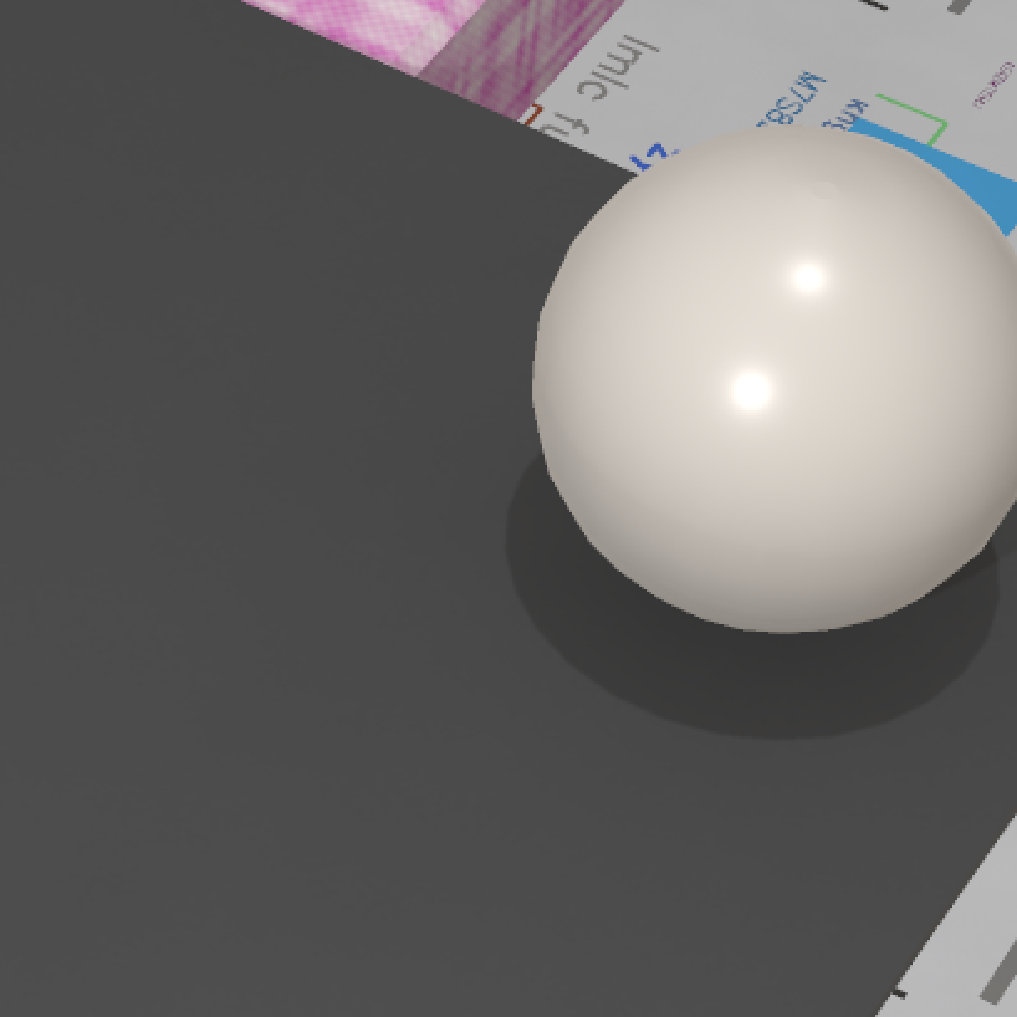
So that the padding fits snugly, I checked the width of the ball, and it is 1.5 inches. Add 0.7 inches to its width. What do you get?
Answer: 2.2 inches
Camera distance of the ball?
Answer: around 12.6 inches
